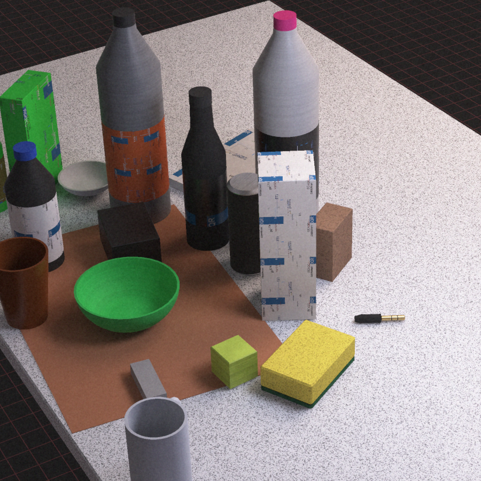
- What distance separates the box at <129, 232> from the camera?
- About 177 centimeters.
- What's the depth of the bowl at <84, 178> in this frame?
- About 198 centimeters.
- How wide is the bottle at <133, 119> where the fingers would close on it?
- About 9 centimeters.
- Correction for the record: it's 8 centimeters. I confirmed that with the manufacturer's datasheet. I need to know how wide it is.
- 8 centimeters.
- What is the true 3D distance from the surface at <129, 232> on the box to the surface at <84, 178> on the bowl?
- About 23 centimeters.
